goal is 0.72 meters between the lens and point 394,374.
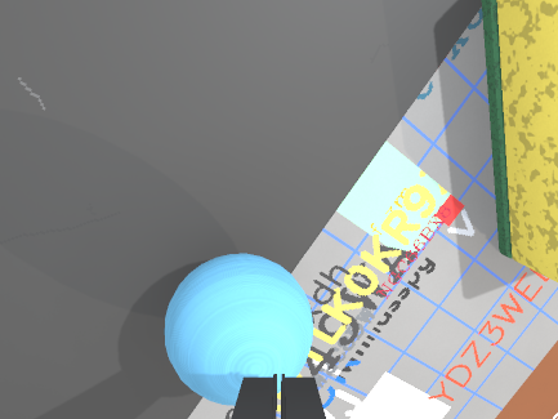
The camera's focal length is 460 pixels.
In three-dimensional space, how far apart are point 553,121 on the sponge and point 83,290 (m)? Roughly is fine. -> About 0.15 meters.
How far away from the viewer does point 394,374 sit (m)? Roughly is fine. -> Roughly 0.18 meters from the viewpoint.
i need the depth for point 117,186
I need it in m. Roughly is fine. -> Estimated at 0.13 meters.
